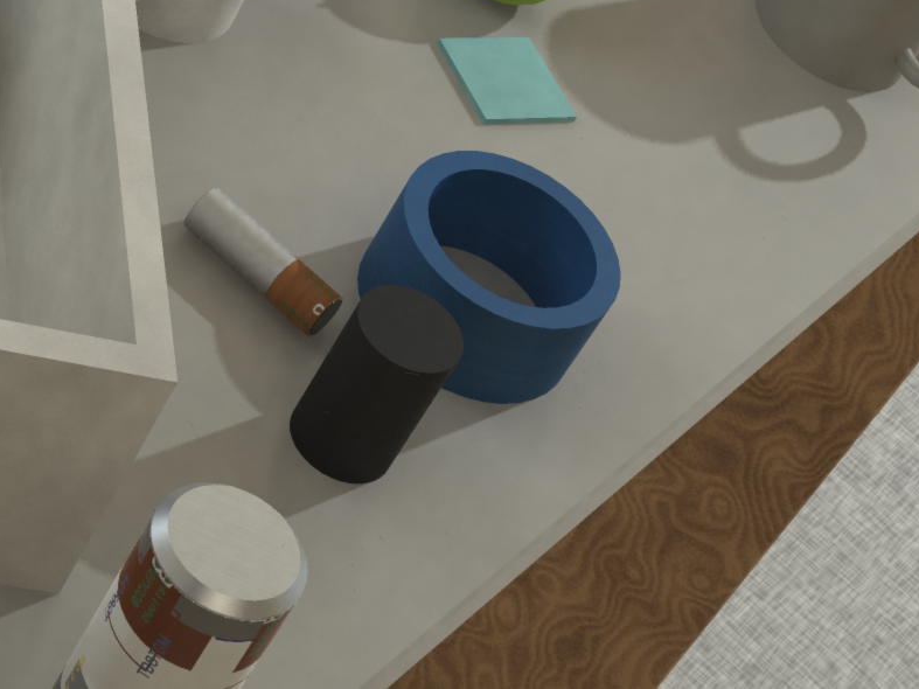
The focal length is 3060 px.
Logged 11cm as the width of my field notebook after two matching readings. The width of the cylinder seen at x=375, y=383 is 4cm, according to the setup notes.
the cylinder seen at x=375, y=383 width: 4cm
